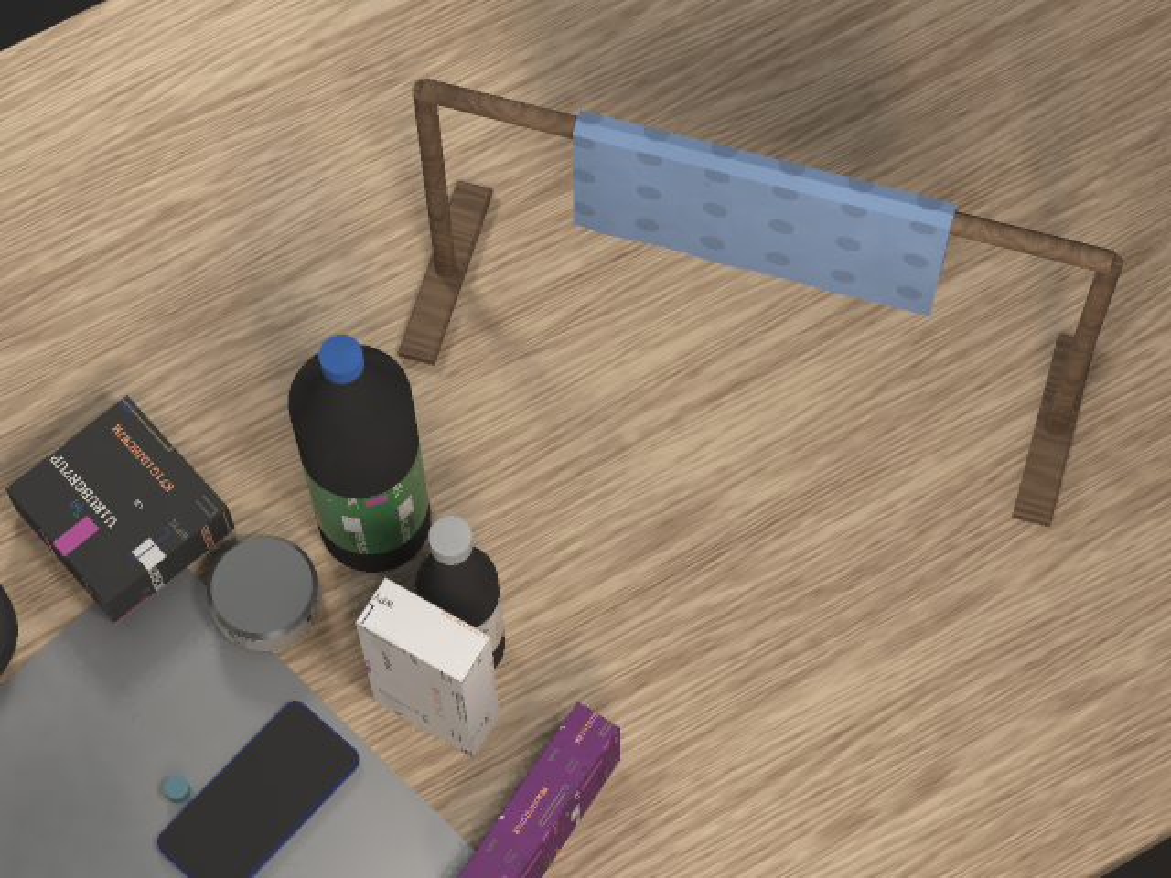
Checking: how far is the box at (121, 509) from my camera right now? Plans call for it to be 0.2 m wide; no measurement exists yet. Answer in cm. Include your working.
Real size ≈ 12.1 cm
Endpoints: (59, 557), (183, 458)
Apparent size = √((183 - 59)² + (557 - 458)²) = 159 px
Focal length ≈ 2990 px
Depth = focal length × real size / apparent size = 2990 × 12.1 / 159 = 227.5 cm
